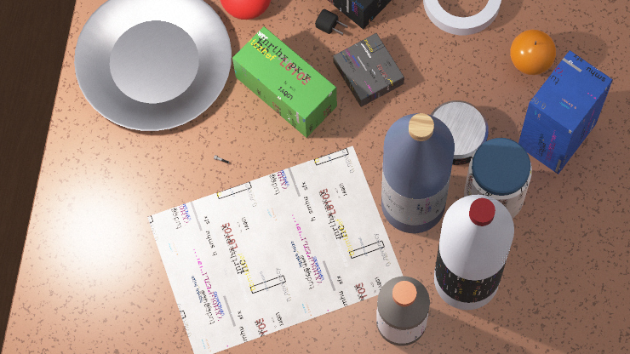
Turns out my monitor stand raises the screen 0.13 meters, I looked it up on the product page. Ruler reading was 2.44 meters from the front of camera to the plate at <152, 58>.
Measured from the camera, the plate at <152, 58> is 2.44 meters away.
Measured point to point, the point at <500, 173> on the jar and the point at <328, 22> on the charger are 0.36 meters apart.
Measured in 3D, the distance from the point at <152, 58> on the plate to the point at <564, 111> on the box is 0.59 meters.
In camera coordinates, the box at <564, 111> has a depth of 2.22 meters.
